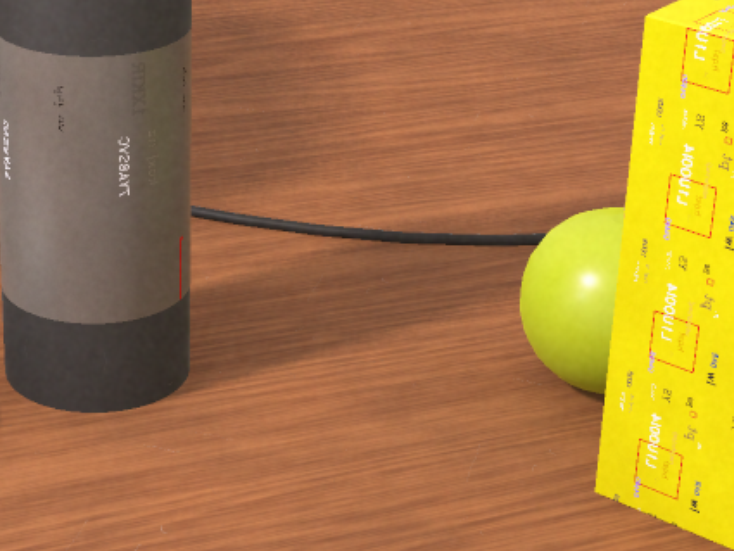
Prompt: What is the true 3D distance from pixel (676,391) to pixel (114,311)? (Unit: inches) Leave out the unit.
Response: 8.6

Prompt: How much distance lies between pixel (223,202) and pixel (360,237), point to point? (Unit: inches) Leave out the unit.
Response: 3

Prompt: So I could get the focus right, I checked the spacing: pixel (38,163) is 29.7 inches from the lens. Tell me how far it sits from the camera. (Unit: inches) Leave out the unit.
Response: 29.7

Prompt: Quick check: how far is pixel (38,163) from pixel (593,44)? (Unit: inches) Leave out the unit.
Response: 20.6

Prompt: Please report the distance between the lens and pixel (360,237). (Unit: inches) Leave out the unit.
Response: 37.2

